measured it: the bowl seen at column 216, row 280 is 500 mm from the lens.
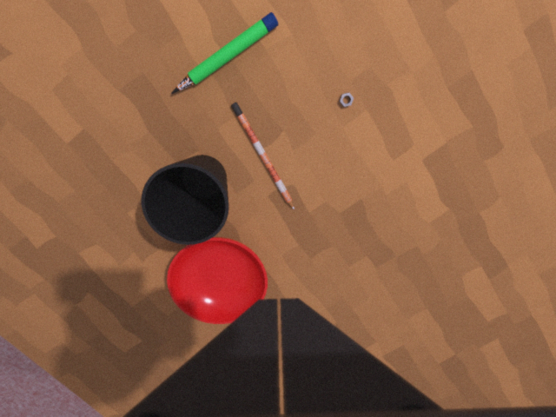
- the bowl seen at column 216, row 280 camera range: 500 mm
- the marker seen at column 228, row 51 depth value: 384 mm
